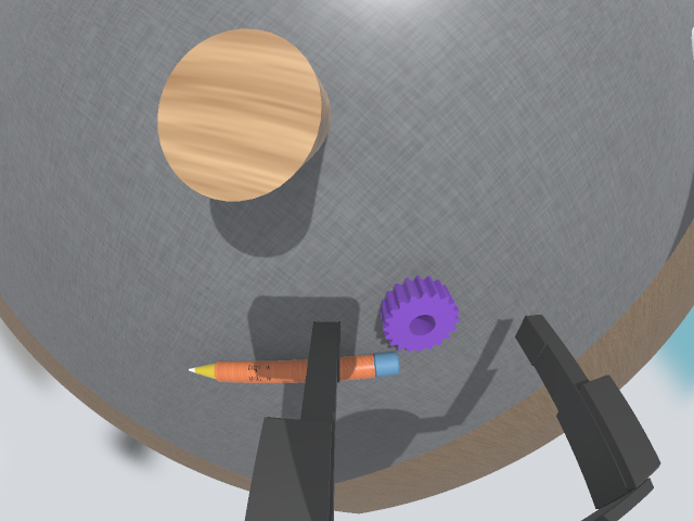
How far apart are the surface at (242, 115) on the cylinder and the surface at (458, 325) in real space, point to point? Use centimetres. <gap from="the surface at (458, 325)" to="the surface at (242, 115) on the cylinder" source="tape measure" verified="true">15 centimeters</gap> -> 15 centimeters
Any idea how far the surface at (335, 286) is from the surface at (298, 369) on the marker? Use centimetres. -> 5.8 centimeters
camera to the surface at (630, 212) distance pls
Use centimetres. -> 11.3 centimeters
